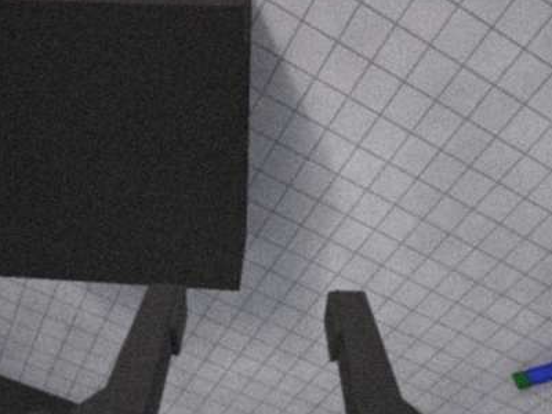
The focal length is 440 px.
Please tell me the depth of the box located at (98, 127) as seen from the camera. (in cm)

16.6 centimeters

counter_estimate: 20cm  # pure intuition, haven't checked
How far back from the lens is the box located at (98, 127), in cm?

16.6 centimeters

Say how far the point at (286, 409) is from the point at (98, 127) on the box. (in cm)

24.8 centimeters

